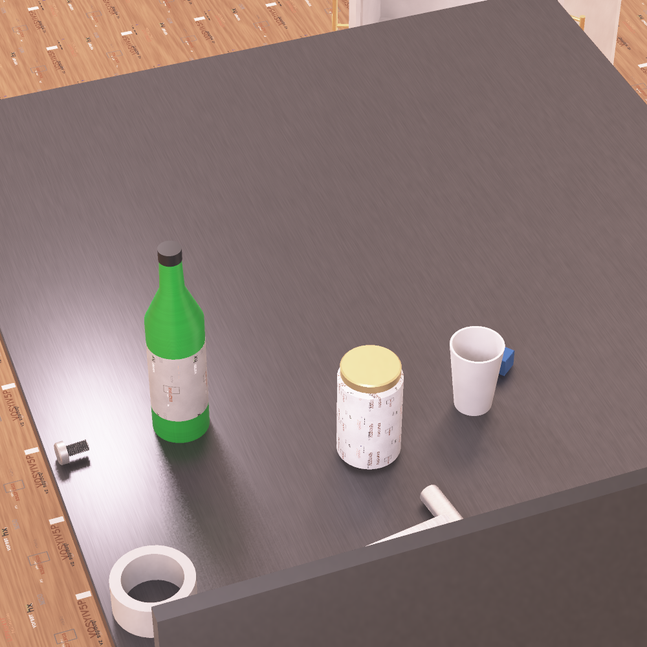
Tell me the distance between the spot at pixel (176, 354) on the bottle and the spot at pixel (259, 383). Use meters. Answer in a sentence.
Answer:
The distance is about 0.22 meters.
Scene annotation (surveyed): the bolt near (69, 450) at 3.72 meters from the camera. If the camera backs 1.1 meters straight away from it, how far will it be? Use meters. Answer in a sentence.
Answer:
That comes to 4.82 meters.
